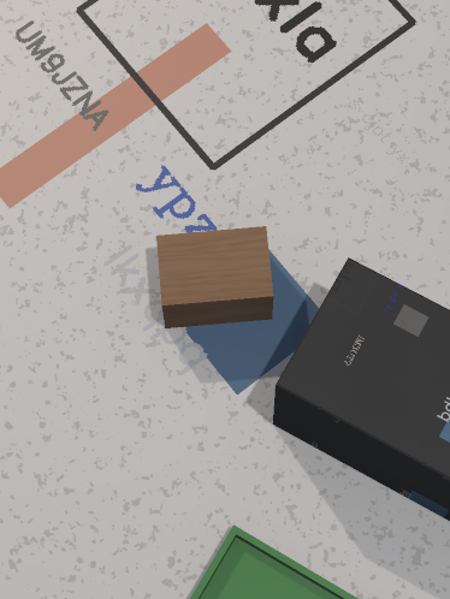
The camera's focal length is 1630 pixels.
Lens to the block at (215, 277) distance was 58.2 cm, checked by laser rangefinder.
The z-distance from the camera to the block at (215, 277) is 58.2 cm.
